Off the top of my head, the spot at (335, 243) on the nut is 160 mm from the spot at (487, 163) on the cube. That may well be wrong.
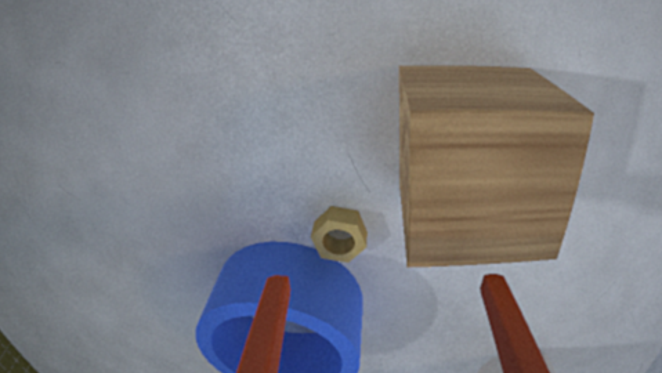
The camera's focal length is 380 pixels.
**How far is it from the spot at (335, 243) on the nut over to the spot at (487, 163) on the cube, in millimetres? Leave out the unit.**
112

